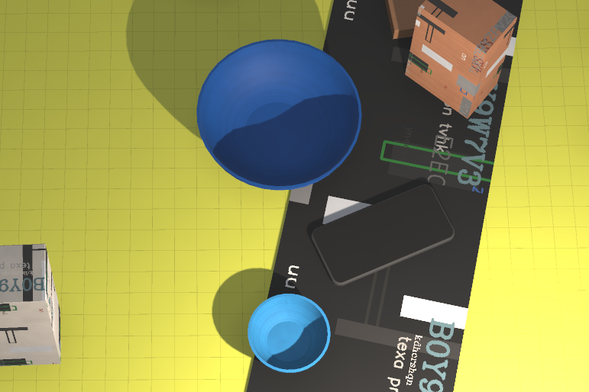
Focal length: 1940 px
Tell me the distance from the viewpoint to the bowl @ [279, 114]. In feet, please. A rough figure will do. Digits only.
7
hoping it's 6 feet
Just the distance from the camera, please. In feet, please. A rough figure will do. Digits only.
7
